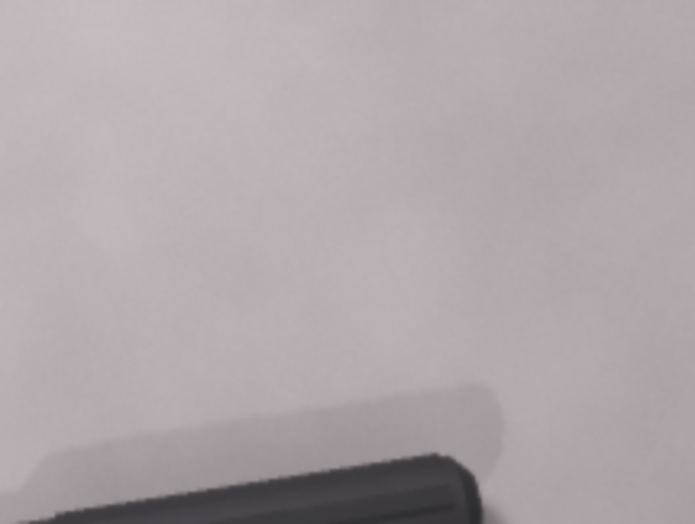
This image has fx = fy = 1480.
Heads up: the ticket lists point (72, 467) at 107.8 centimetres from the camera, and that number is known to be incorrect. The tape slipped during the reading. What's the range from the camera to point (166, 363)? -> 23.5 centimetres
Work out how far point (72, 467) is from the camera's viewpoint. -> 23.4 centimetres
